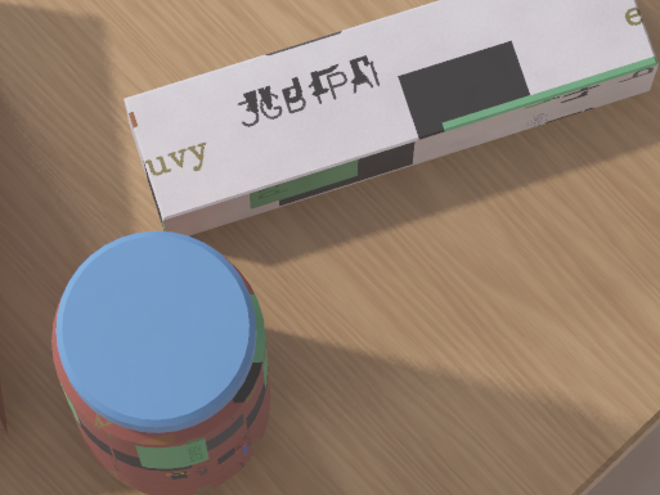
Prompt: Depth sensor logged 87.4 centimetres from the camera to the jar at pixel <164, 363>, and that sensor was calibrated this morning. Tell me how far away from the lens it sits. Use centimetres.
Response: 87.4cm

